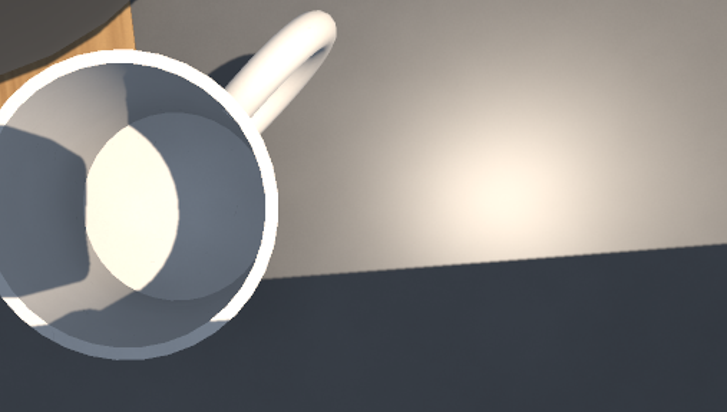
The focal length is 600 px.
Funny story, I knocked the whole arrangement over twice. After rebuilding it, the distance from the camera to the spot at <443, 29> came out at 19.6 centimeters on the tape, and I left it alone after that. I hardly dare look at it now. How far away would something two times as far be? 39.2 centimeters
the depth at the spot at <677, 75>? about 20.6 centimeters
